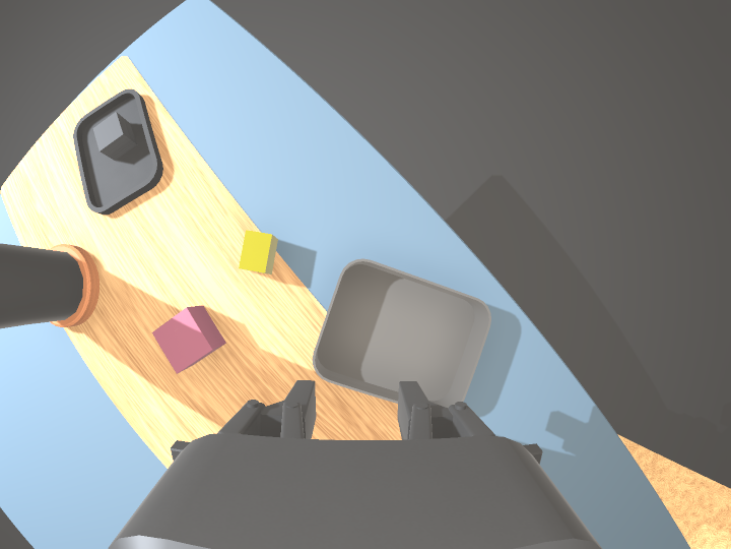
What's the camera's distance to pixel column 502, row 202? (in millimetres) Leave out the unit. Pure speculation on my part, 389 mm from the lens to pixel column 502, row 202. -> 1306
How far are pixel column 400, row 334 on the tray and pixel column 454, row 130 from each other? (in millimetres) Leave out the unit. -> 1157
